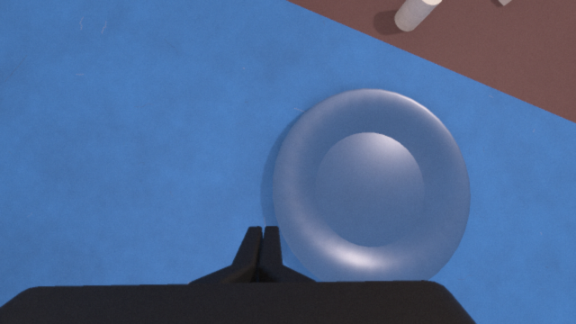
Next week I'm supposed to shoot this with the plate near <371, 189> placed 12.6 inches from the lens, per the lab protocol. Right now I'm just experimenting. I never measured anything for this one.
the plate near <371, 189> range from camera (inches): 12.3
